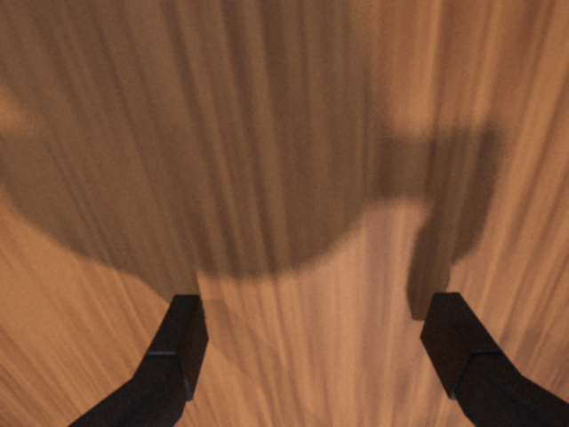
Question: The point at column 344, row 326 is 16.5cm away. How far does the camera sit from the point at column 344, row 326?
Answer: 16.5cm

